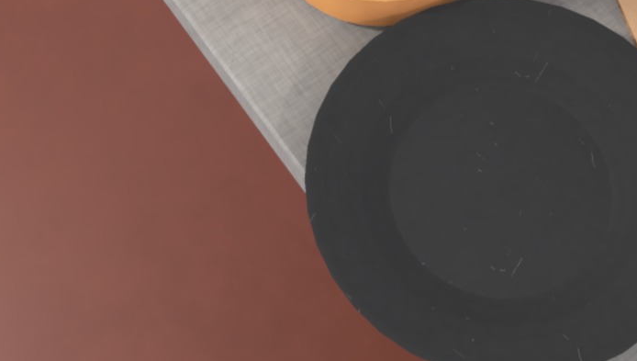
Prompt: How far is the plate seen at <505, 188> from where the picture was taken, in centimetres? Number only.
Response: 52

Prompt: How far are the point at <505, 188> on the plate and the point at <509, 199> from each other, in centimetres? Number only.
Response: 0.6

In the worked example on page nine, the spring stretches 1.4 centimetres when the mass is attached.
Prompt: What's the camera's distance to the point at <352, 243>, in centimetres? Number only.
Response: 50

